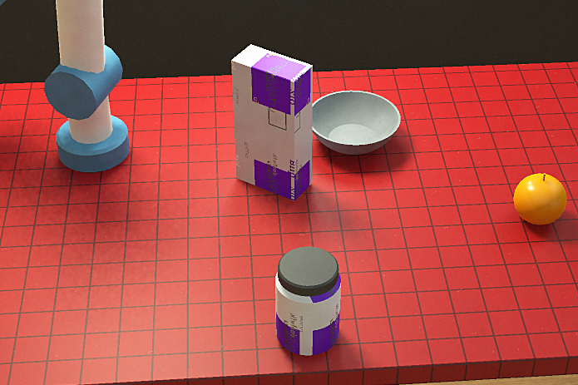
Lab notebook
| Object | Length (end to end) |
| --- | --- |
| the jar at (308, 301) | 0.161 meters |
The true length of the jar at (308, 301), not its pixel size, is 0.161 meters.
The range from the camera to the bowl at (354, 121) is 2.106 meters.
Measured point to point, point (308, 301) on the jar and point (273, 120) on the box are 0.392 meters apart.
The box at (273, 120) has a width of 0.136 meters.
